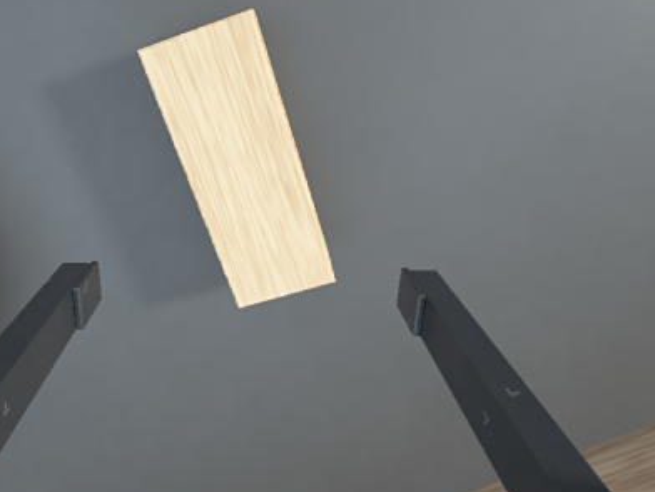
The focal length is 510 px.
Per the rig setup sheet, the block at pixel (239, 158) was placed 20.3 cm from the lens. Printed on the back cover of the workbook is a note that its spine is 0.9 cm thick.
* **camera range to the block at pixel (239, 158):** 20.3 cm.
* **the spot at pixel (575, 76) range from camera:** 24 cm.
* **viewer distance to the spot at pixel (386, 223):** 26 cm.
